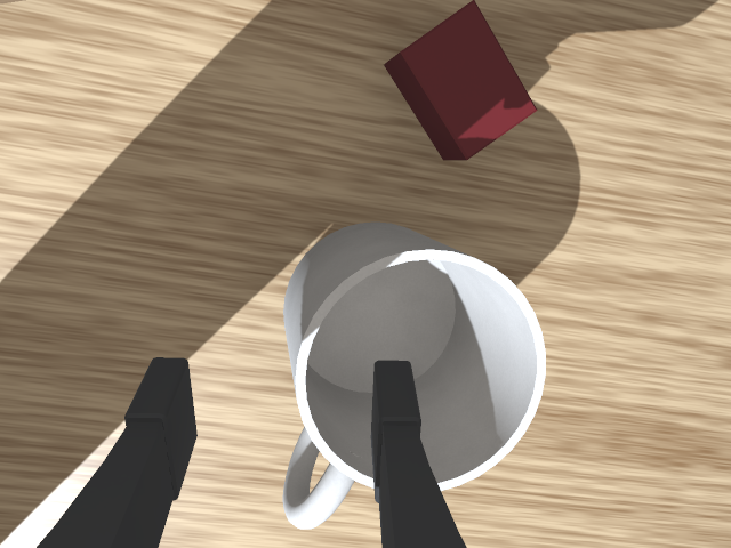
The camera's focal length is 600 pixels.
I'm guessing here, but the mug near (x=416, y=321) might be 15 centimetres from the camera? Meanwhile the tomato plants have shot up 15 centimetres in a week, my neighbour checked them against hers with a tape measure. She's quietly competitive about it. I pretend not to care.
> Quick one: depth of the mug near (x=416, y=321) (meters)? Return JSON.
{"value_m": 0.259}
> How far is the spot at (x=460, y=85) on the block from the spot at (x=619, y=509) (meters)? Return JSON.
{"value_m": 0.219}
